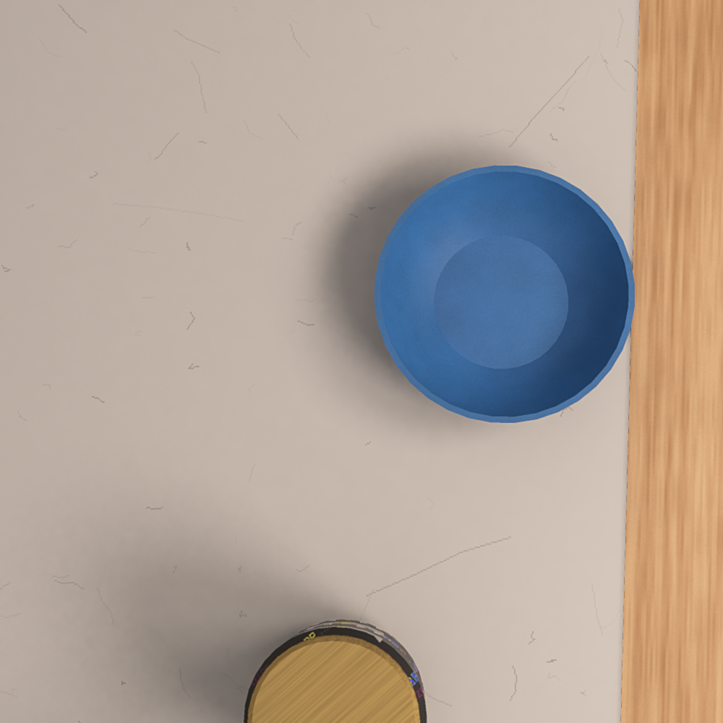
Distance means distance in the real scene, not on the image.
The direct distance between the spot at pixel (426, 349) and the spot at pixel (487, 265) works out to 5.3 centimeters.
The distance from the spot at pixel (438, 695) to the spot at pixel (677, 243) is 25.2 centimeters.
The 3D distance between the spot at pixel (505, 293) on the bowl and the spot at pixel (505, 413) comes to 6.7 centimeters.
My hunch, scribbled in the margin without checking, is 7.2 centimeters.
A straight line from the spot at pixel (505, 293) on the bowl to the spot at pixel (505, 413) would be 6.7 centimeters long.
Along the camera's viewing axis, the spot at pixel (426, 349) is 89.2 centimeters out.
